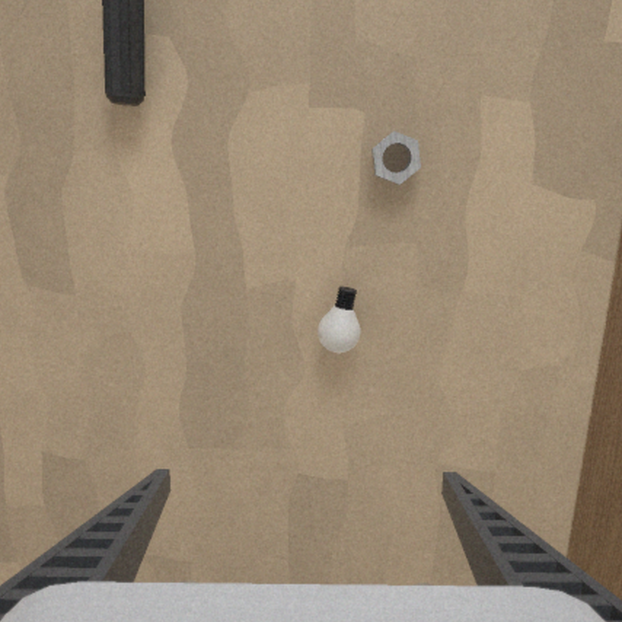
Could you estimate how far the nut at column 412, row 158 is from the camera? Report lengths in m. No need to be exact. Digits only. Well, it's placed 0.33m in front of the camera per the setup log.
0.33

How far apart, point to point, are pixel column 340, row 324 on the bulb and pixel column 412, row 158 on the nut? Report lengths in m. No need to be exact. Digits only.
0.1

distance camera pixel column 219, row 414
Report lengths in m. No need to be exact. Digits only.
0.38

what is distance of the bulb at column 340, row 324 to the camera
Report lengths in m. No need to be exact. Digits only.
0.34

